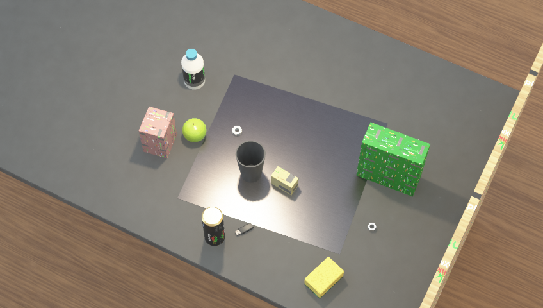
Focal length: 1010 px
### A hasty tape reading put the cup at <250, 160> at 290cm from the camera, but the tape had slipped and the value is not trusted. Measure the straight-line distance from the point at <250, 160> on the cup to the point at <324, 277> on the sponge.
38cm

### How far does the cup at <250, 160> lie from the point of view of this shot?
268cm

